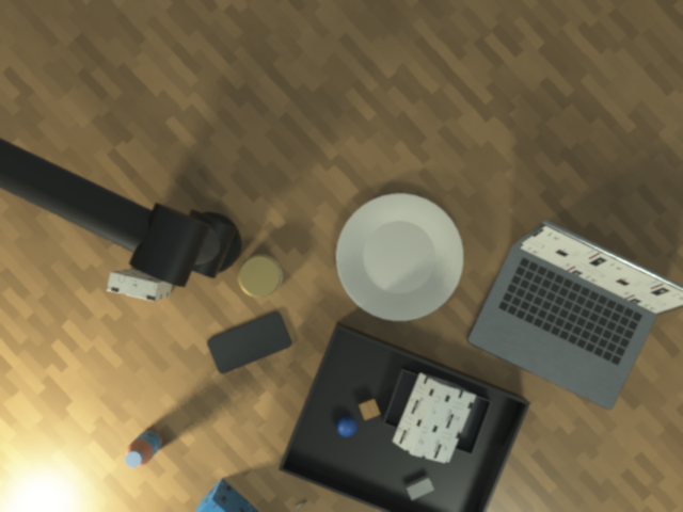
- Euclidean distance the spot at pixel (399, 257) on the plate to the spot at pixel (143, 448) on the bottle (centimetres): 61
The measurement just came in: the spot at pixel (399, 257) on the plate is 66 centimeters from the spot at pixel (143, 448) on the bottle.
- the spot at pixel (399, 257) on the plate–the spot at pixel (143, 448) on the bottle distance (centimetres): 66
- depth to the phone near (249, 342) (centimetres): 207
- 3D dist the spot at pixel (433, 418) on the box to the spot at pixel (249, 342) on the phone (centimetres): 42
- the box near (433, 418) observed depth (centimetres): 197
